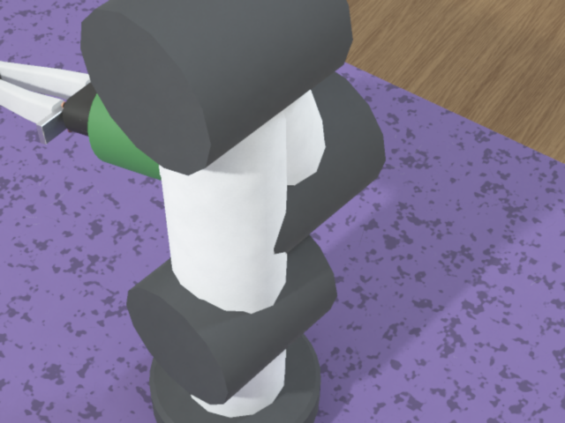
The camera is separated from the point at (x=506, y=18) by 215.3 cm.
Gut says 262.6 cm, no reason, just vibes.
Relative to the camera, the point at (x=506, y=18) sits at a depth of 215.3 cm.
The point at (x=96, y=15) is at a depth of 58.2 cm.
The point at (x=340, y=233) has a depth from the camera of 100.7 cm.
